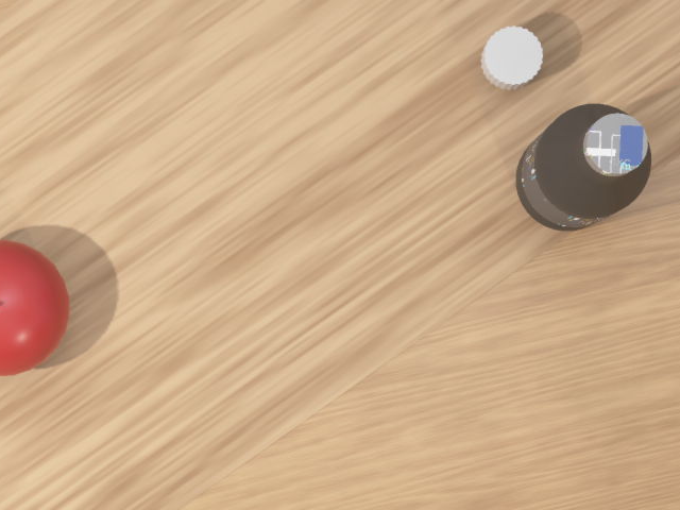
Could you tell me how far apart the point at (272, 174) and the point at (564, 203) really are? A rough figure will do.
0.2 m
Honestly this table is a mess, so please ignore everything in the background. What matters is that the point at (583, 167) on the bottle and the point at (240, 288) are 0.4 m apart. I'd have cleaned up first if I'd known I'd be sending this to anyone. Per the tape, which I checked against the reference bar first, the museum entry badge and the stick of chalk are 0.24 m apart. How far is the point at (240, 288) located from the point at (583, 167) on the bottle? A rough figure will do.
0.4 m
